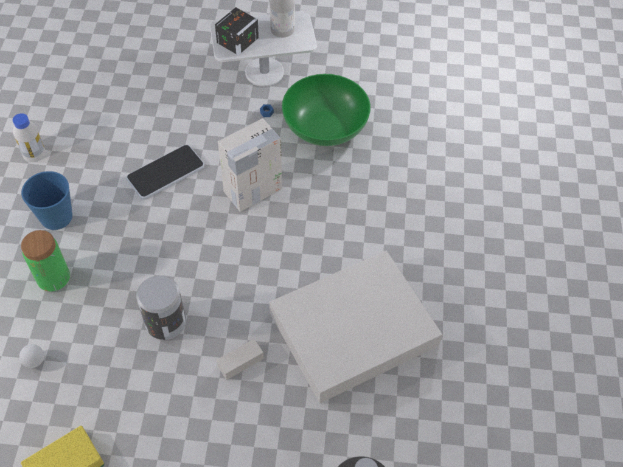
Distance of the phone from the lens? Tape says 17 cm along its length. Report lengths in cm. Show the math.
True size = 17.0 cm (given)
Edge pixels: (133, 188), (197, 155)
Apparent size = sqrt((197 - 133)**2 + (188 - 155)**2) = 72 px
Focal length ~ 840 px
Distance = focal length * true size / apparent size = 840 * 17.0 / 72 = 198.3 cm
